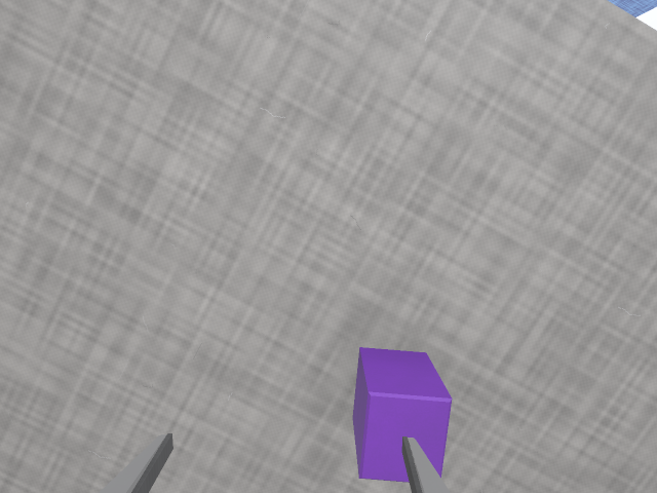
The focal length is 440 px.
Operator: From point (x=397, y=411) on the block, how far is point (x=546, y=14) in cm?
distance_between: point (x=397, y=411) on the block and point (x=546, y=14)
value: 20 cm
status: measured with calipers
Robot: 20 centimetres
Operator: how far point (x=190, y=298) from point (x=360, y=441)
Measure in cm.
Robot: 11.4 centimetres
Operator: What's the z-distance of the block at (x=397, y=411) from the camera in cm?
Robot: 19.2 centimetres
